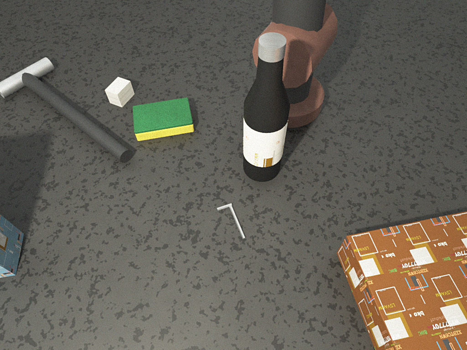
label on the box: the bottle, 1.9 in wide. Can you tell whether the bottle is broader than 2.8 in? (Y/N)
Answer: N
